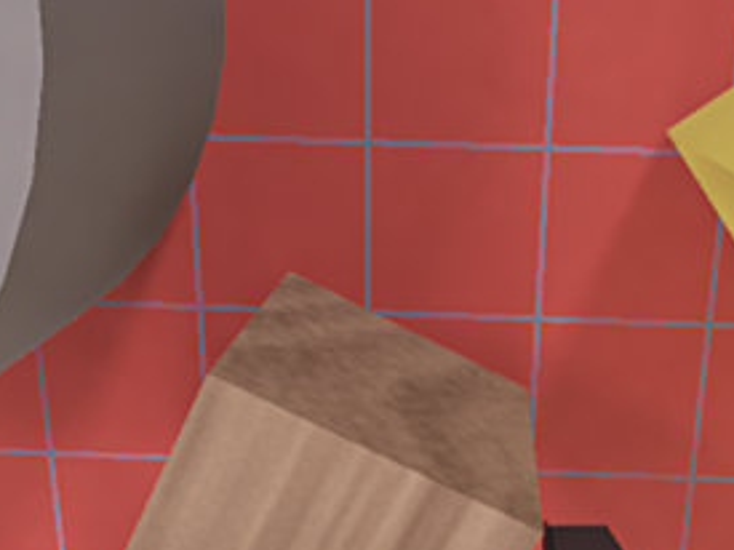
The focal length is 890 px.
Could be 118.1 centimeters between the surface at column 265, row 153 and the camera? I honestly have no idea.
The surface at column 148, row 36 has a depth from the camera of 9 centimeters.
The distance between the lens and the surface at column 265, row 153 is 11.8 centimeters.
